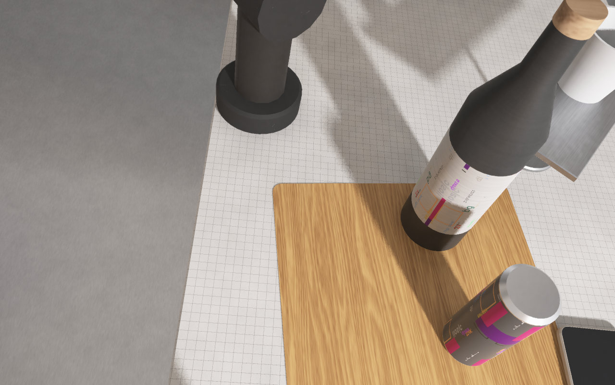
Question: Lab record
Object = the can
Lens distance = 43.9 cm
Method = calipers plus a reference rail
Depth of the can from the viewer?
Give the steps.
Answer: Distance ≈ 43.9 cm (from the question)
Answer: 43.9 cm
